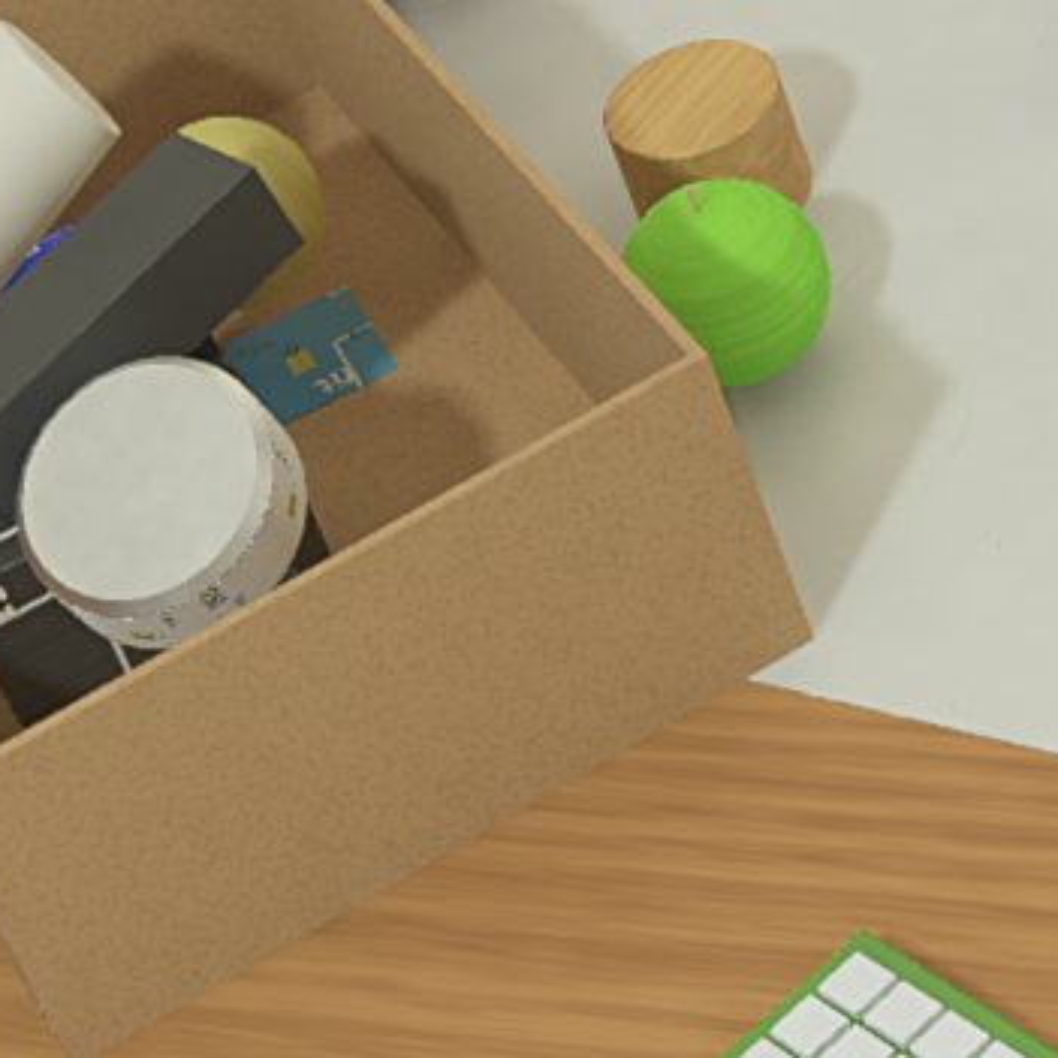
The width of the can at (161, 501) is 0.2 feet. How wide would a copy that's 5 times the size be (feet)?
Going by the figure you gave, it's 1 foot.
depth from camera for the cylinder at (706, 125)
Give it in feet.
Depth: 4.3 feet.
